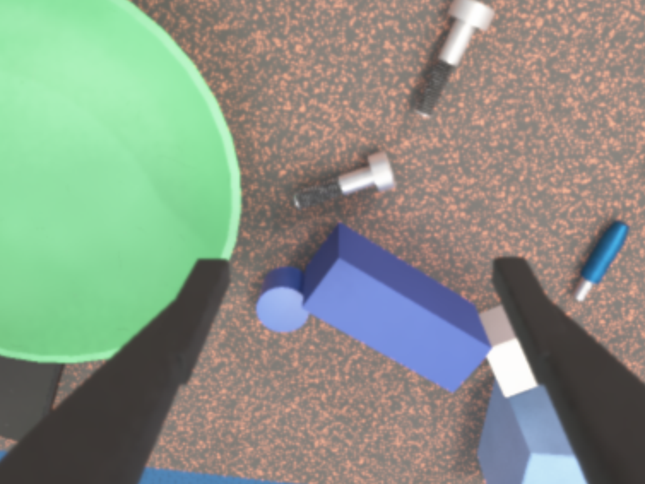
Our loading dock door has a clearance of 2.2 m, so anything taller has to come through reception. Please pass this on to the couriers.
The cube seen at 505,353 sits 0.24 m from the camera.
